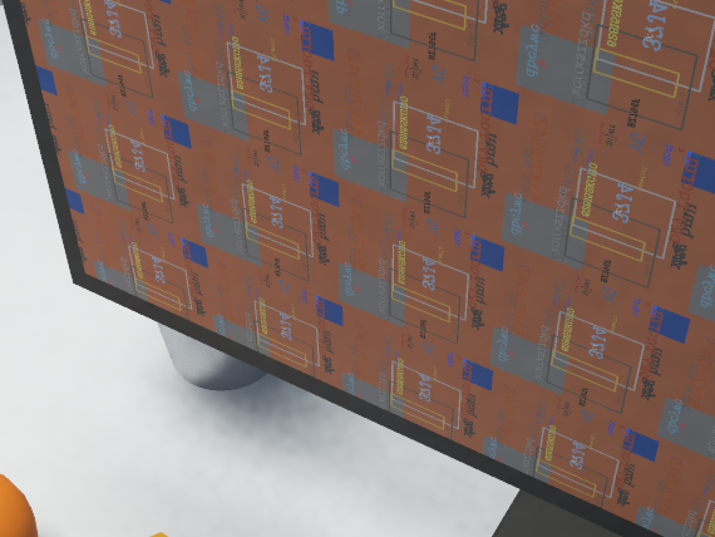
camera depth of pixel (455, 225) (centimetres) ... 38
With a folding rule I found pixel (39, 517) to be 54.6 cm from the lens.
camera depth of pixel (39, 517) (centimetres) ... 54.6
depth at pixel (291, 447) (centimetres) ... 56.9
